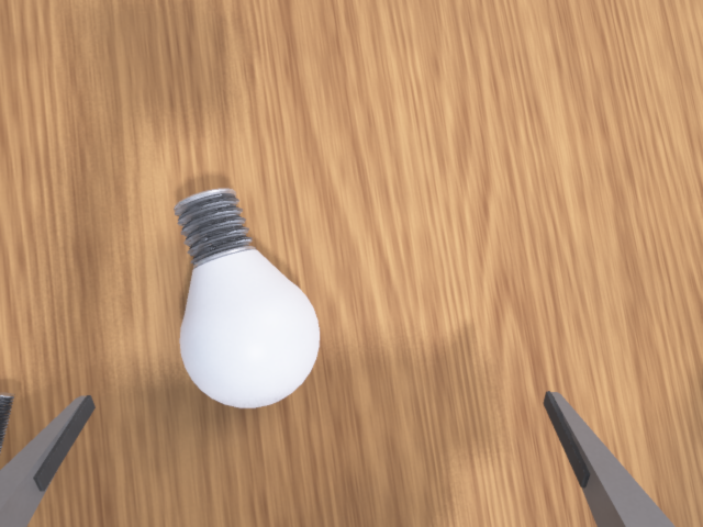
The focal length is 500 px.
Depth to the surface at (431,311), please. Close to 15.7 cm.
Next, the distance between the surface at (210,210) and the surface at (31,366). Somewhere around 6.4 cm.
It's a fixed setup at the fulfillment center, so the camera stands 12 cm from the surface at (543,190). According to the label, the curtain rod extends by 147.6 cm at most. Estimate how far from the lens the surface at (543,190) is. 12 cm, going by the figure you gave.
